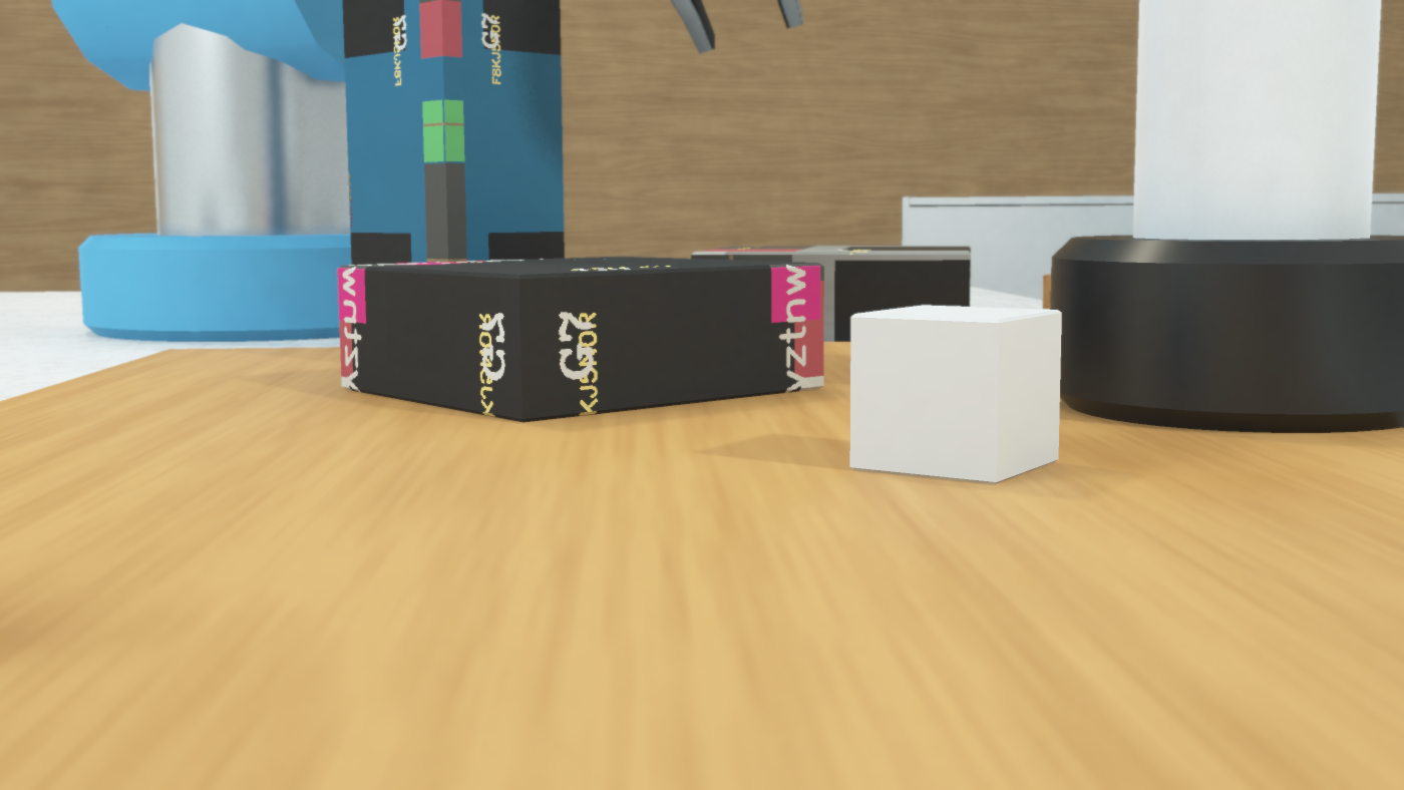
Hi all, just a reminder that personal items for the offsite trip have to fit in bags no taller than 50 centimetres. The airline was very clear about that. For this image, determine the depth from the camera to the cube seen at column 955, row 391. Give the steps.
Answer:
Physical size ~ 3.4 cm
Edge pixels: (851, 392), (1059, 396)
Size in the image = sqrt((1059 - 851)**2 + (396 - 392)**2) = 208 px
Focal length ~ 1530 px
Depth = focal length * physical size / size in the image = 1530 * 3.4 / 208 = 25.0 cm
